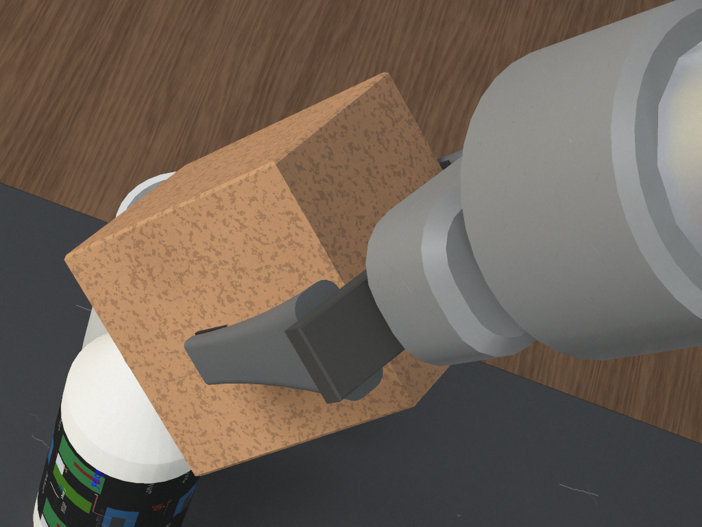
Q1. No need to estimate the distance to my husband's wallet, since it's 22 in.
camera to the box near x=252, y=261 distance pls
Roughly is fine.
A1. about 18 in

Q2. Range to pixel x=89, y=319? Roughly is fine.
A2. about 34 in

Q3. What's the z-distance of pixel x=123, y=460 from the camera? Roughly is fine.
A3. about 28 in

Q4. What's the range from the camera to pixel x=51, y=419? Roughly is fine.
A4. about 33 in

